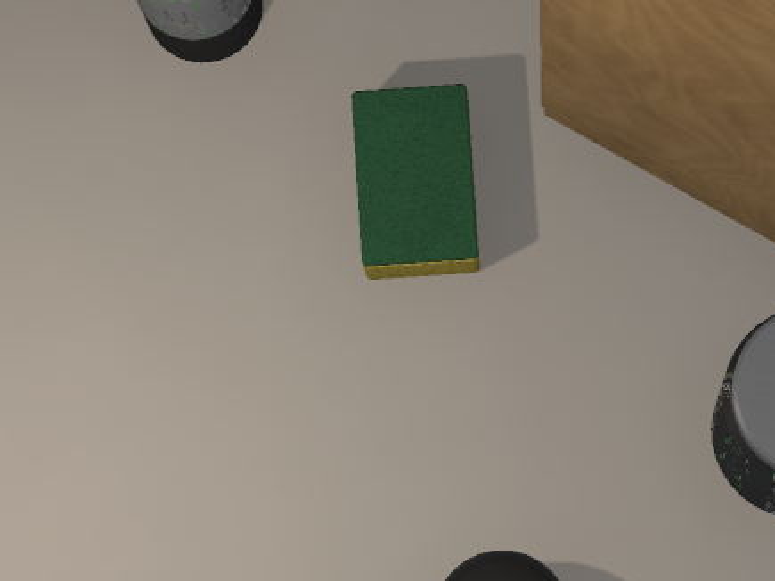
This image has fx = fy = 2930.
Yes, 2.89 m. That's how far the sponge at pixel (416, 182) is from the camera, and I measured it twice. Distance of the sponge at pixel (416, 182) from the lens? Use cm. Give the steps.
Distance = 289.0 cm, as given
There's nothing to calculate: the depth is 289.0 cm.
